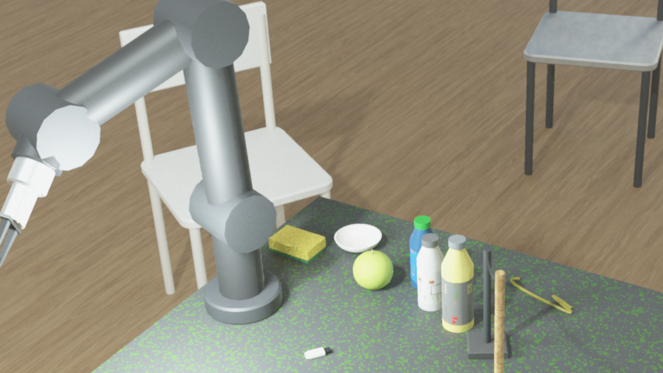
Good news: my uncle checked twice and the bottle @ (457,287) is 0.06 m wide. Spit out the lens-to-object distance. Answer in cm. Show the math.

Real size ≈ 6.0 cm (given)
Edge pixels: (441, 283), (473, 283)
Size in the image = 473 - 441 = 32 px
Focal length ≈ 1180 px
Depth = focal length * real size / size in the image = 1180 * 6.0 / 32 = 221.2 cm
